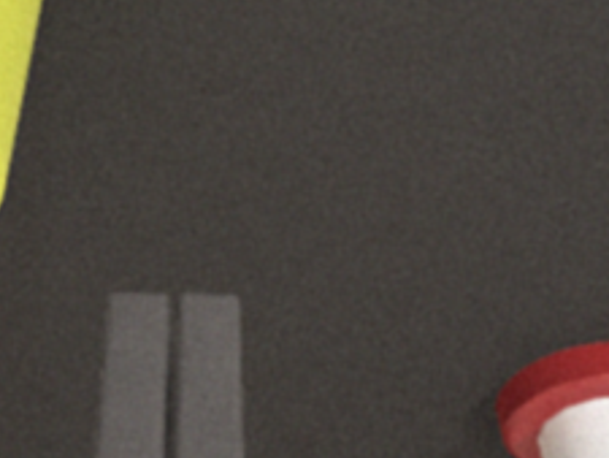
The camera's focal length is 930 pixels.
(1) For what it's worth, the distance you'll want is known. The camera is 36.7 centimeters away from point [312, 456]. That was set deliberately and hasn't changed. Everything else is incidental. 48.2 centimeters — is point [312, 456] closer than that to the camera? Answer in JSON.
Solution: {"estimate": true}
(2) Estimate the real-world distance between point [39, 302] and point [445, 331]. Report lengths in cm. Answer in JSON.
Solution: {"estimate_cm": 13.2}
